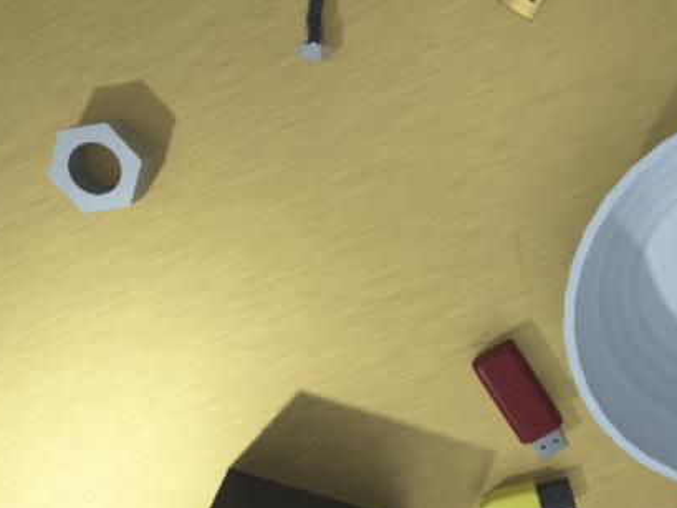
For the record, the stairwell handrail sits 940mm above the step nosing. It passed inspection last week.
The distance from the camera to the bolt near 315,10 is 254mm.
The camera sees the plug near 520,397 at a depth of 276mm.
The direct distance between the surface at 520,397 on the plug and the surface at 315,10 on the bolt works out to 139mm.
